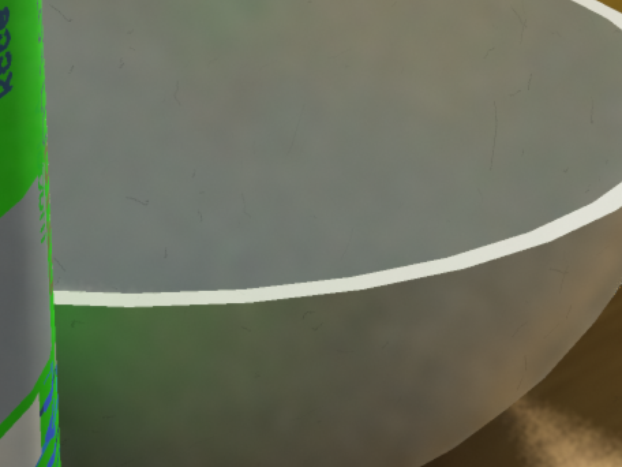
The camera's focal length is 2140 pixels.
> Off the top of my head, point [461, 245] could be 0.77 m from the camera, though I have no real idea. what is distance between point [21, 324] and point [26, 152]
0.014 m.
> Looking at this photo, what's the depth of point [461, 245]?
0.304 m.
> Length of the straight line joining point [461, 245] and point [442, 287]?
0.087 m.
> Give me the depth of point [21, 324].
0.168 m.
